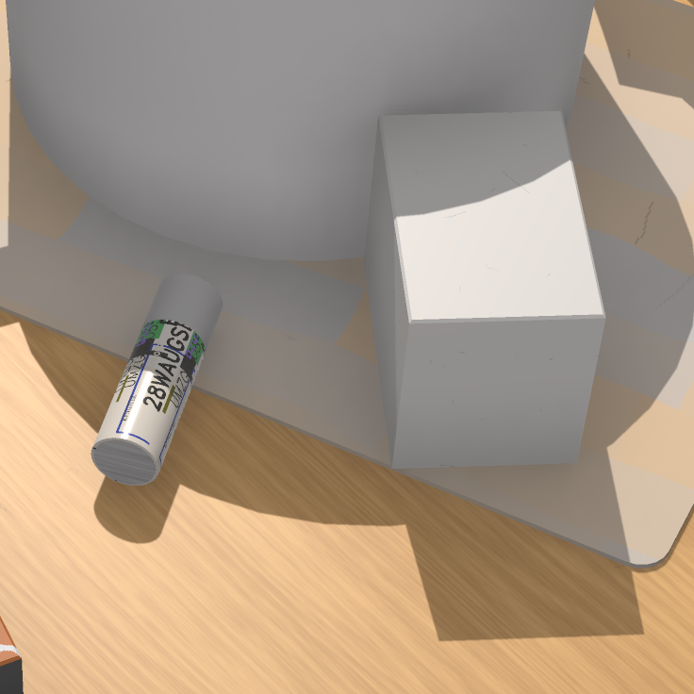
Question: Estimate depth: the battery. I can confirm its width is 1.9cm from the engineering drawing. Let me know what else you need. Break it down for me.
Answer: Actual size = 1.9 cm (from the question)
Edge pixels: (126, 367), (189, 391)
Size in the image = √((189 − 126)² + (391 − 367)²) = 67 px
Focal length ≈ 2740 px
Distance from the camera = focal length × actual size / size in the image = 2740 × 1.9 / 67 = 77.7 cm
